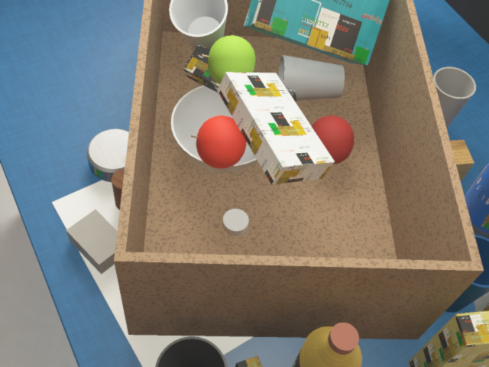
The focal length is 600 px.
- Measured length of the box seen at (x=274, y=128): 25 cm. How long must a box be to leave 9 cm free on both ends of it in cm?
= 43
